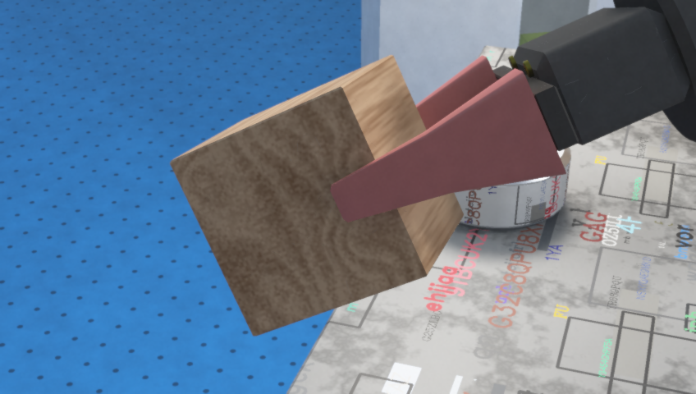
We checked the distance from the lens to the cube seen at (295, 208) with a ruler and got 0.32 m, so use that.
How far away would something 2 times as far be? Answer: That would be 0.64 m.
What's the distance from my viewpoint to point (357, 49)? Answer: That's 3.424 m.
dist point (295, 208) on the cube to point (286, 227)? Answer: 0.007 m
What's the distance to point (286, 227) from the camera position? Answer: 0.322 m from the camera.
